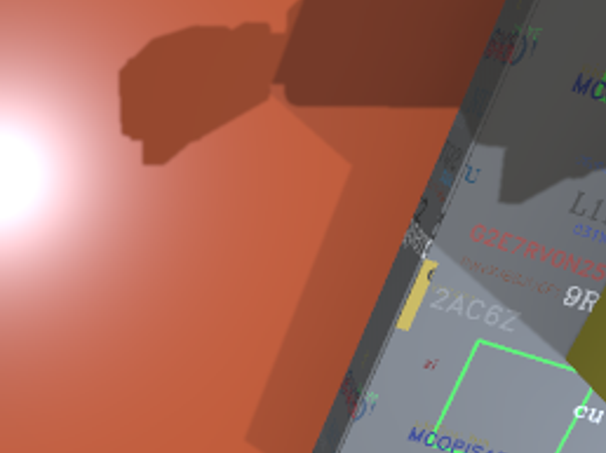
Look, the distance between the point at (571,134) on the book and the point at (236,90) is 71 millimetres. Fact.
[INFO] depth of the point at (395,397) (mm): 183
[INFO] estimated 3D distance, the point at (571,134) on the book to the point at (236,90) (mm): 71
